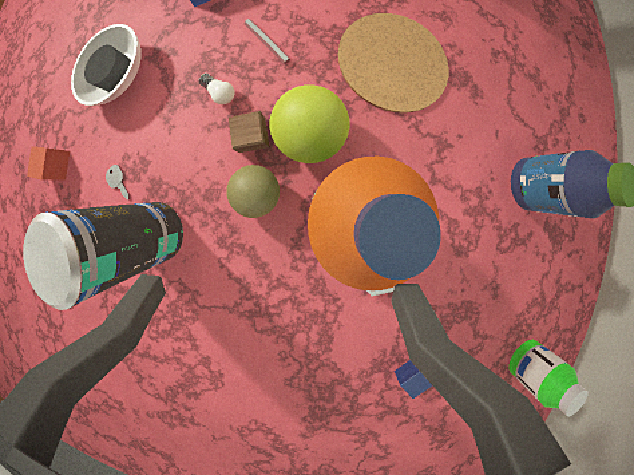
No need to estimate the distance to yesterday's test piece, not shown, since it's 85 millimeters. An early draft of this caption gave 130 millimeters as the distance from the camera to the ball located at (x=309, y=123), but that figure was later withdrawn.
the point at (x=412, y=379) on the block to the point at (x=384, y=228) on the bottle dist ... 198 millimeters
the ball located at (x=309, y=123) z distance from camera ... 170 millimeters
